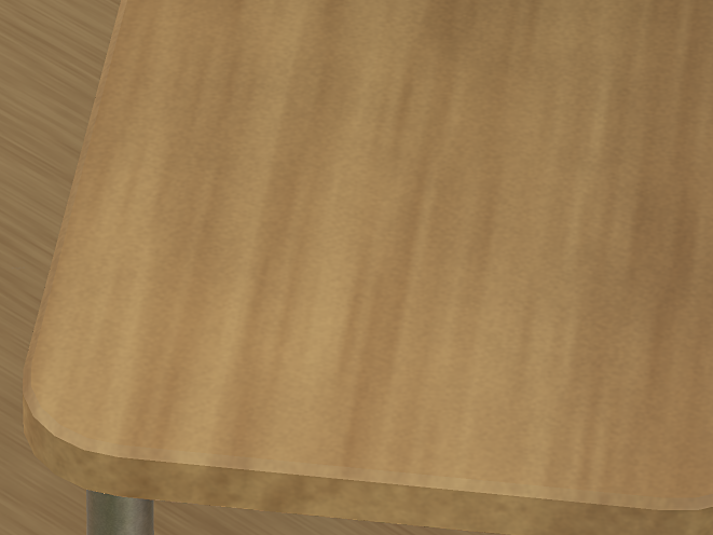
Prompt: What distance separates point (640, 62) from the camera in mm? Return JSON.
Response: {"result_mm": 625}

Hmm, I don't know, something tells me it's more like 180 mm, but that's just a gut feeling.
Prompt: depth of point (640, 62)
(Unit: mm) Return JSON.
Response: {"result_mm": 625}

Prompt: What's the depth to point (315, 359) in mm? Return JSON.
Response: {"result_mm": 581}

